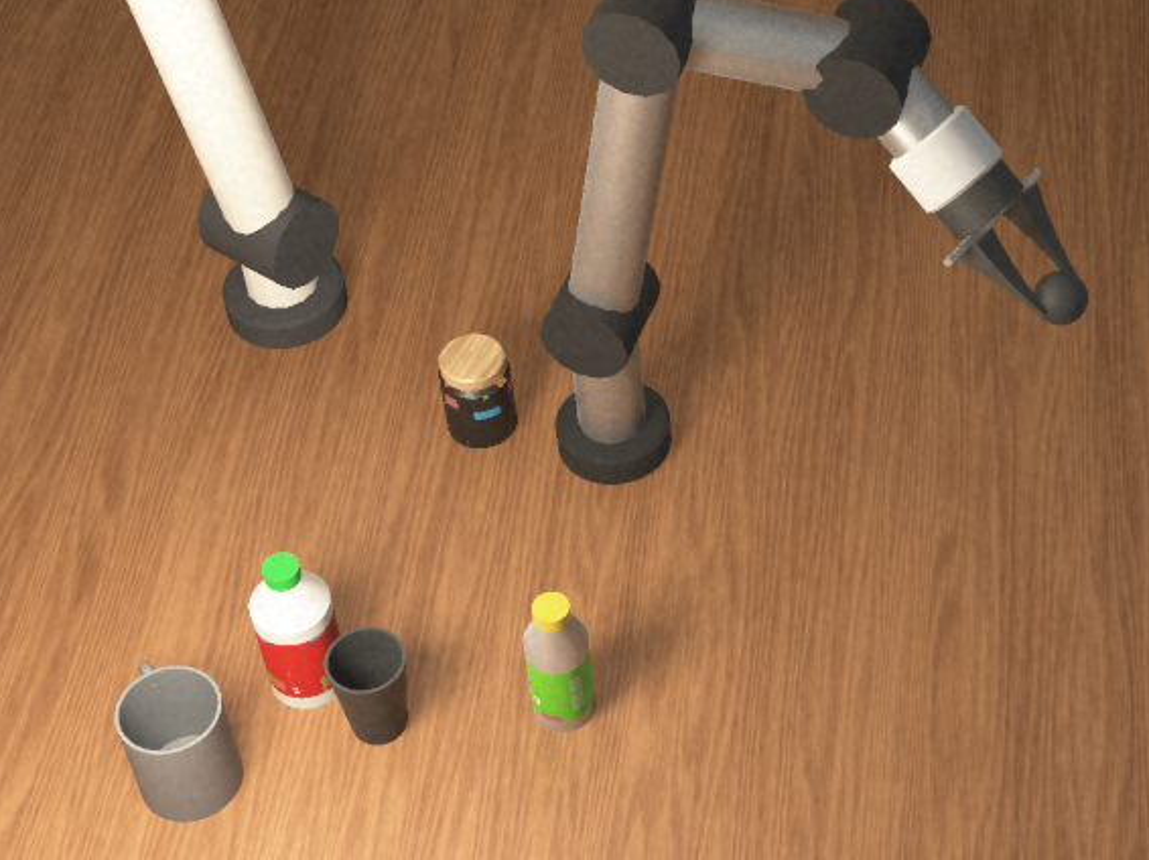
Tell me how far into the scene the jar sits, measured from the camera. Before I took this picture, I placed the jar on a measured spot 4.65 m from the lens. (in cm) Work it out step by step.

Depth ≈ 465.0 cm (your figure)
Answer: 465.0 cm
